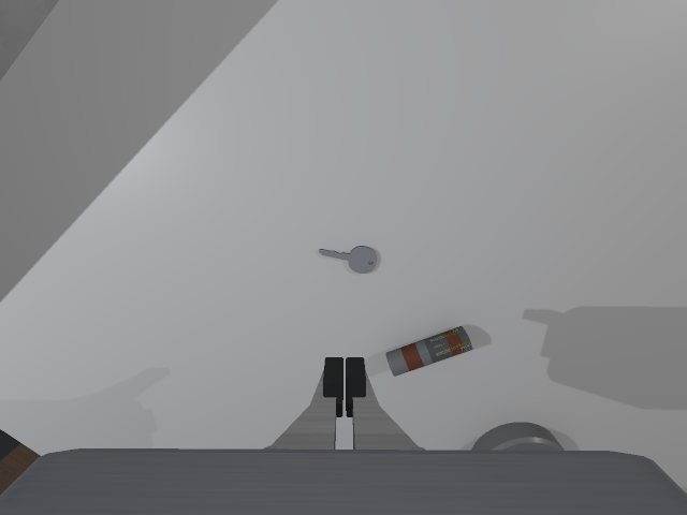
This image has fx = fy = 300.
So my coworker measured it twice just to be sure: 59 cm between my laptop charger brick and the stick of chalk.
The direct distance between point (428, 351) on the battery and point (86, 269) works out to 29.5 cm.
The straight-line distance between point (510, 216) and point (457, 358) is 13.4 cm.
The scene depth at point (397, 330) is 26.5 cm.
